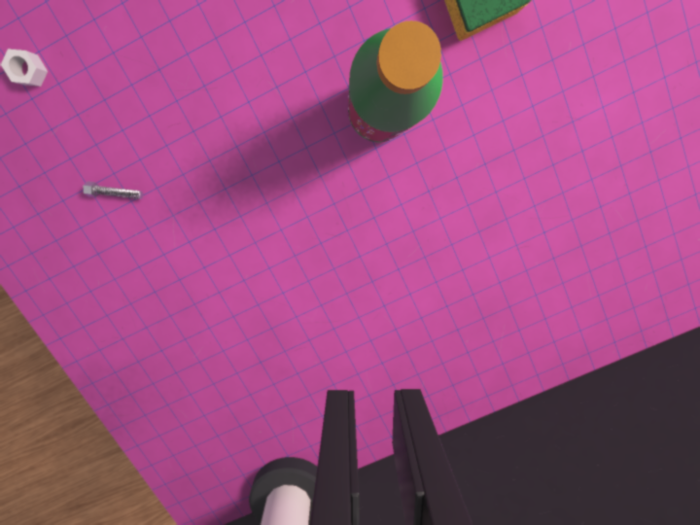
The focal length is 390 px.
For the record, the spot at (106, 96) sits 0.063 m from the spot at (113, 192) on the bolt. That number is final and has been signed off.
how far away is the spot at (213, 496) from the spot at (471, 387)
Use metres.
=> 0.241
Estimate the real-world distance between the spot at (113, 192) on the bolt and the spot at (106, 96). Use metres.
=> 0.063
